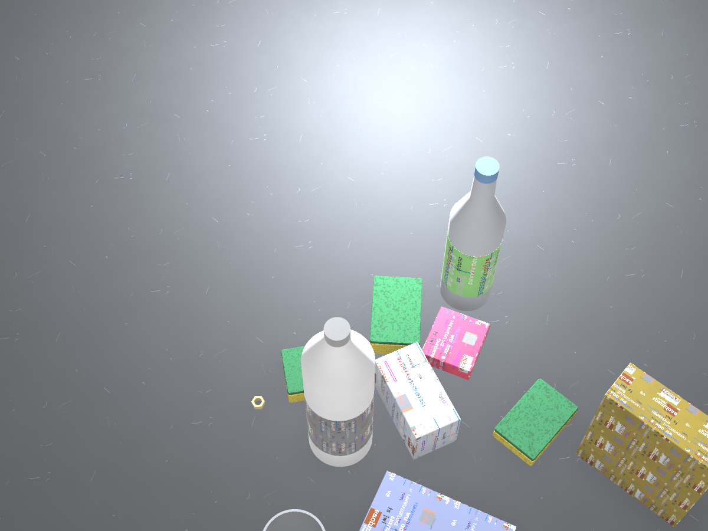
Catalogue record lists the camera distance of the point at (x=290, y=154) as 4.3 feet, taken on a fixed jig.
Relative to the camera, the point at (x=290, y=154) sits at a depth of 4.3 feet.
